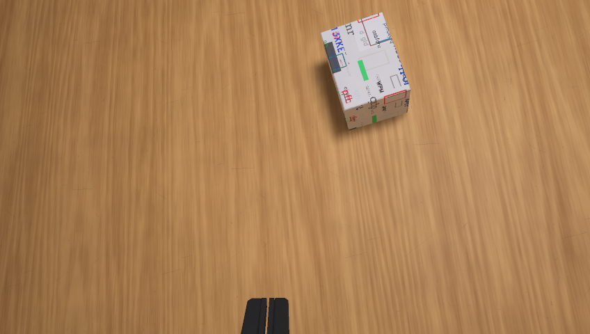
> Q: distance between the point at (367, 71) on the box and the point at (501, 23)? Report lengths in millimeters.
166
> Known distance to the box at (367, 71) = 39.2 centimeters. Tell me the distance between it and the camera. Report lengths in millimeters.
392
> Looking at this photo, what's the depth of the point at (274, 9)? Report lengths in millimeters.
498
